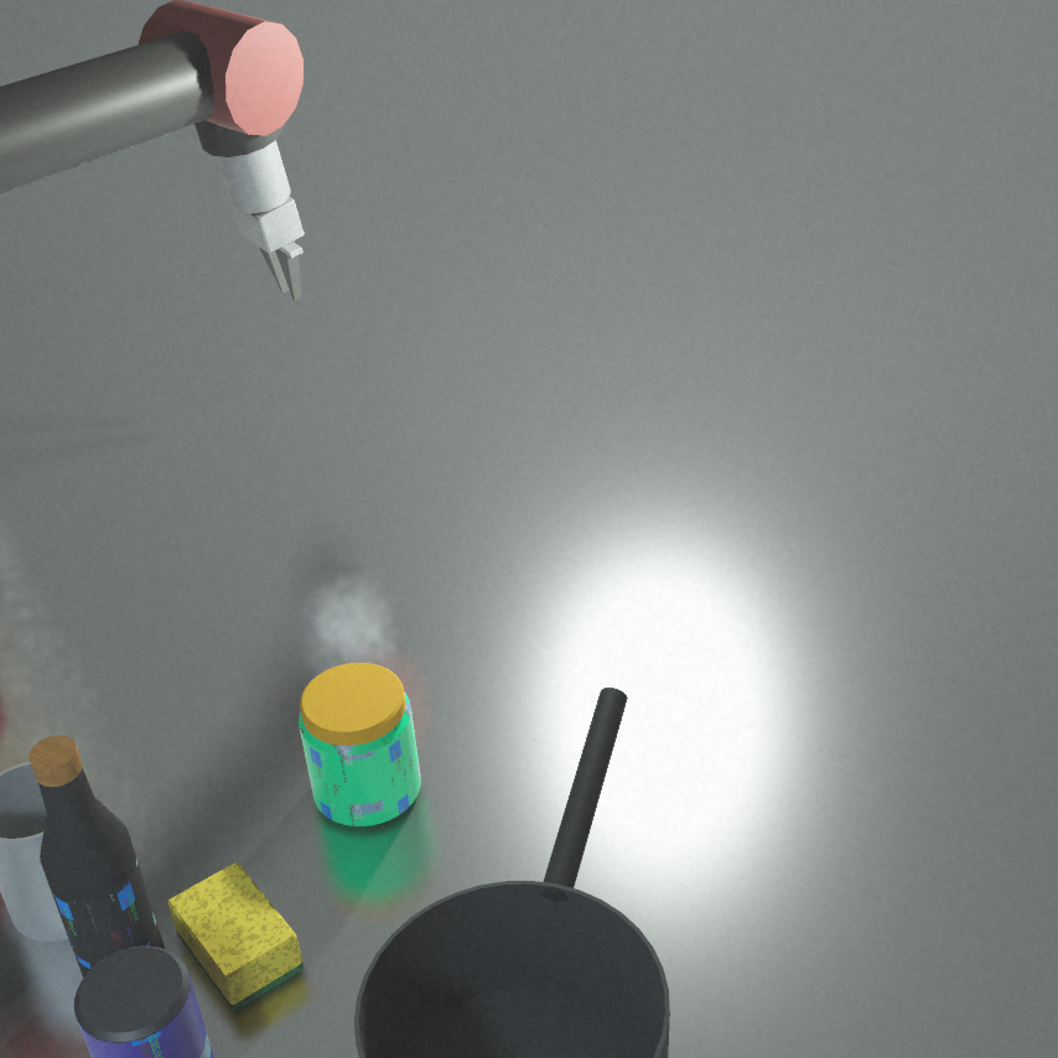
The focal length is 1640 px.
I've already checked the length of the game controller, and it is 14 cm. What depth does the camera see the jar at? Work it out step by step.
Real span ≈ 12.7 cm
Opposite edges: (344, 665), (376, 823)
Span in the image = √((376 - 344)² + (823 - 665)²) = 161 px
Depth = focal length × real span / span in the image = 1640 × 12.7 / 161 = 129.4 cm
